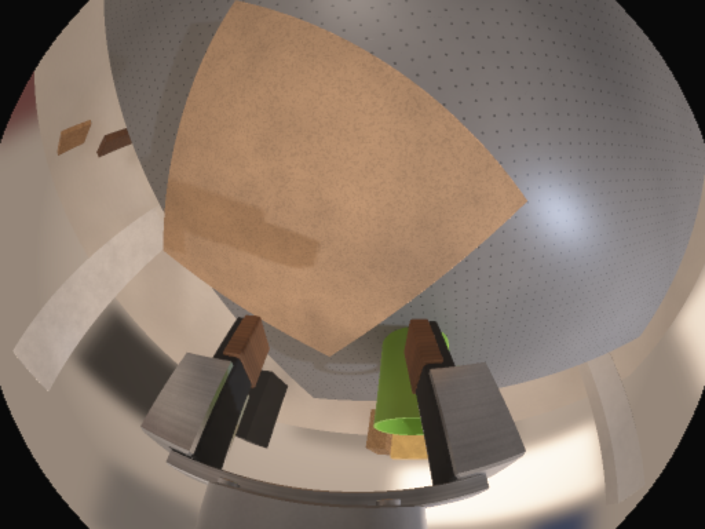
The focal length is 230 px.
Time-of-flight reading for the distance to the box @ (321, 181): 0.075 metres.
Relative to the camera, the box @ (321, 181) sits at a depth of 0.075 metres.
